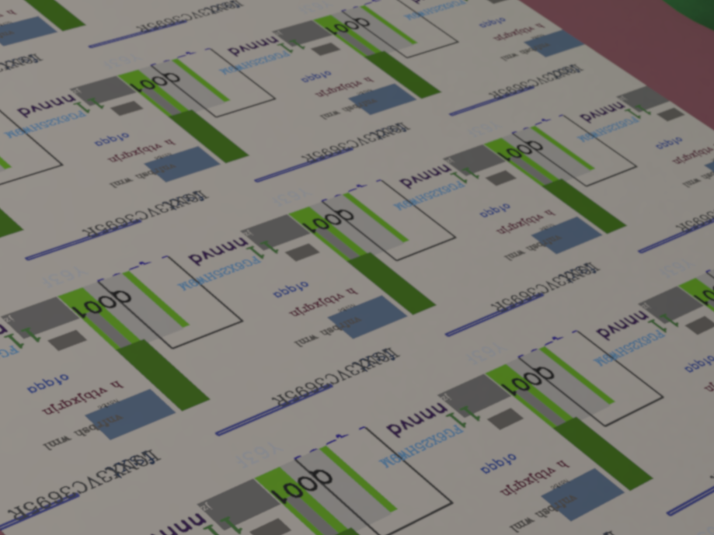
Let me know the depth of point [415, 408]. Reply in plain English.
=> It's roughly 0.381 meters from the lens.
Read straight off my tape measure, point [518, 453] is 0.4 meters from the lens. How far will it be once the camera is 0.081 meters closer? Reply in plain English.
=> It works out to 0.319 meters.
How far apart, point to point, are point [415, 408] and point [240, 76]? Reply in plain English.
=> Straight line: 0.117 meters.
